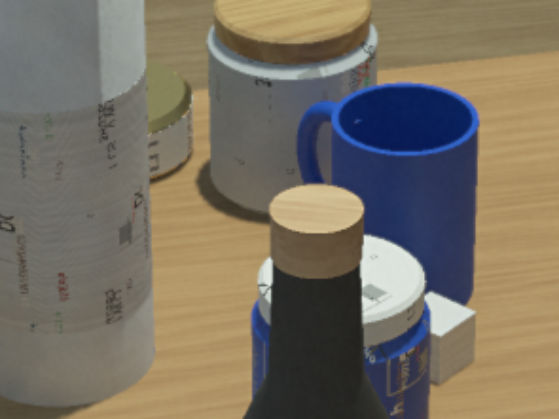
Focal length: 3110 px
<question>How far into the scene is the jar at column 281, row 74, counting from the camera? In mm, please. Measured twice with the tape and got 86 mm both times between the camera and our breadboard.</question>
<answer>1520 mm</answer>
